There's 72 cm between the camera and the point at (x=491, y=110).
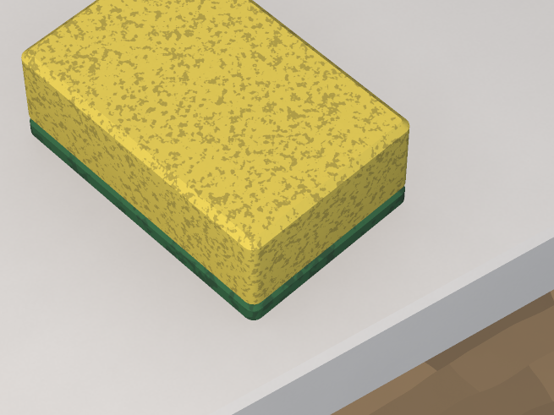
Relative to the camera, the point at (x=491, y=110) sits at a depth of 72 cm.
